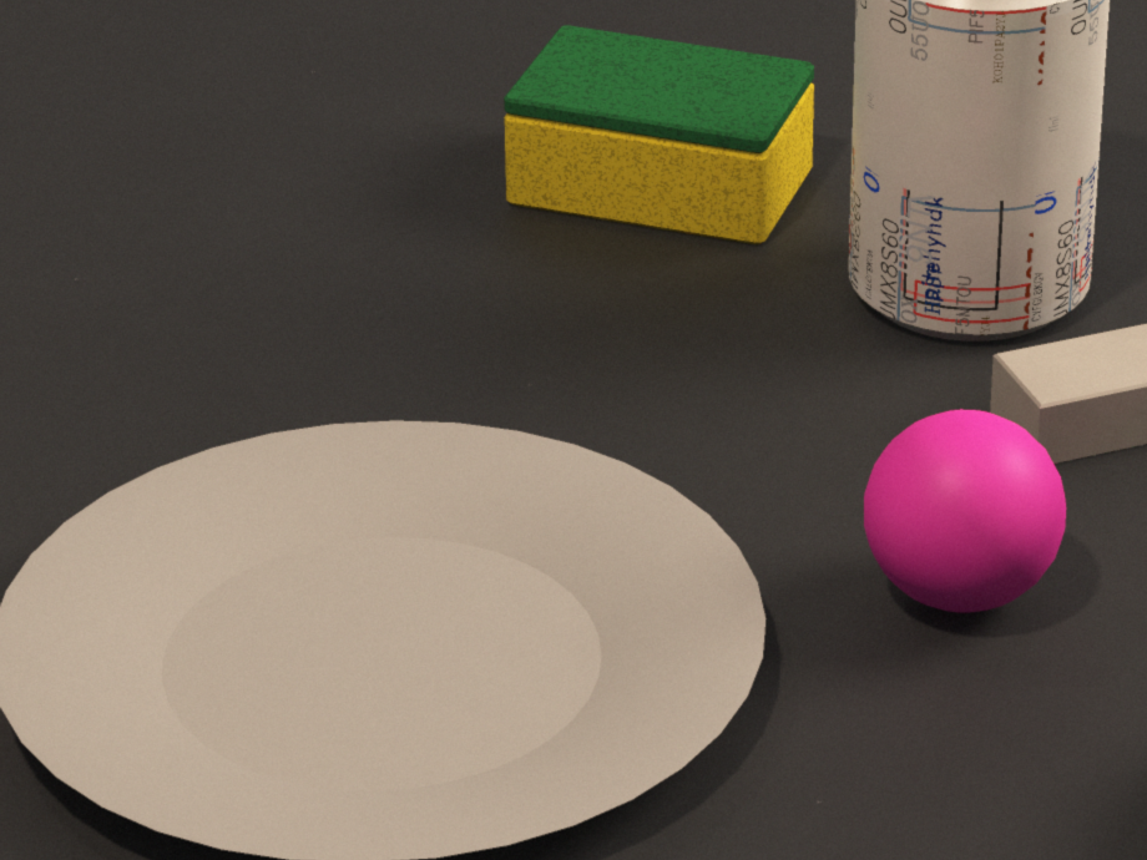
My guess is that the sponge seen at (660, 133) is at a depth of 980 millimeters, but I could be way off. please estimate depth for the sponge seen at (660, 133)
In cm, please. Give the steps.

Physical span ≈ 10.4 cm
Edge pixels: (507, 111), (811, 157)
Apparent span = sqrt((811 - 507)^2 + (157 - 111)^2) = 307 px
Focal length ≈ 3970 px
Distance from the camera = focal length * physical span / apparent span = 3970 * 10.4 / 307 = 134.5 cm
